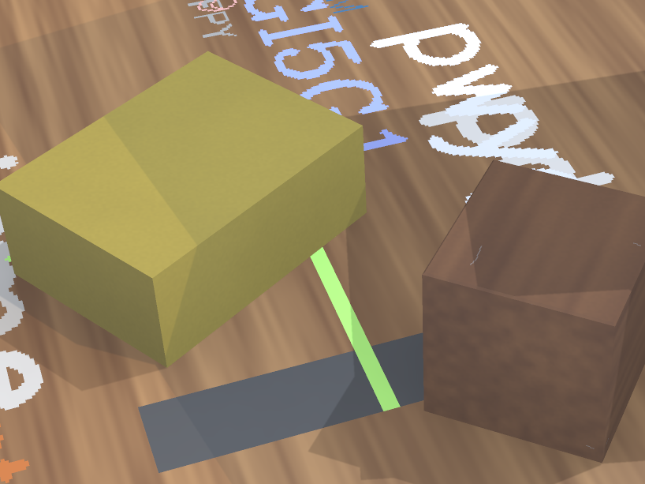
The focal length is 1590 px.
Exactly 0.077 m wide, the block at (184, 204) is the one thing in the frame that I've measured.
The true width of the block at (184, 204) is 0.077 m.
